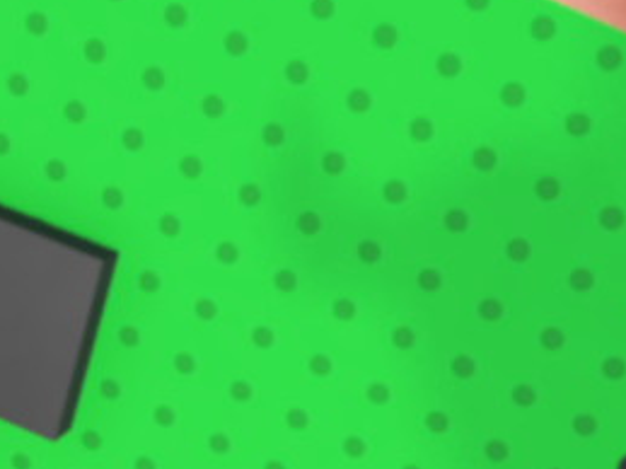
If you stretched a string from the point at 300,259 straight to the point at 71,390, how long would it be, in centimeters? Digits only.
7.3
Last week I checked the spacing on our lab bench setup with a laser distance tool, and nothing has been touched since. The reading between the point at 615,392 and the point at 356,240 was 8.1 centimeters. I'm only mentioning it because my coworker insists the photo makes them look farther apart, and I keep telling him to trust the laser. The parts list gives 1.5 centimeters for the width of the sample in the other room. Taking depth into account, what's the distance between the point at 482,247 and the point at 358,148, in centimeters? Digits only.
4.2
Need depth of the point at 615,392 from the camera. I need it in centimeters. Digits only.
32
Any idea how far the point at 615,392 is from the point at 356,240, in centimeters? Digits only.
8.1
